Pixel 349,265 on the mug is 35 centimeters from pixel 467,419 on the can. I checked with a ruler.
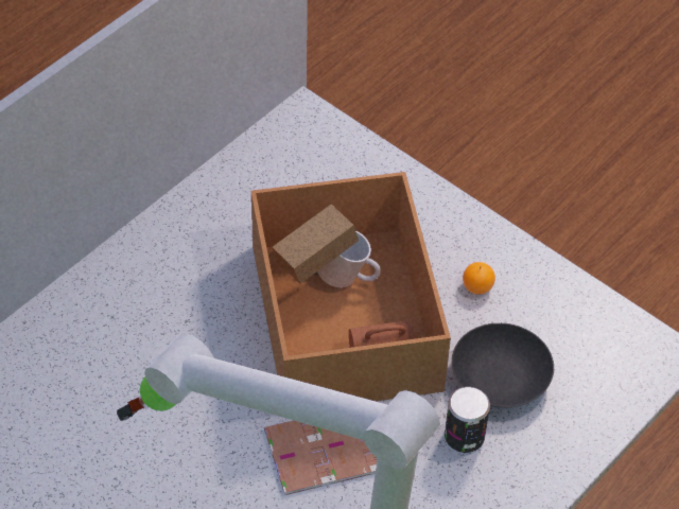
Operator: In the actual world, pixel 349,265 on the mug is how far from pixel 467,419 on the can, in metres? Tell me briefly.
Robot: Straight line: 0.35 m.
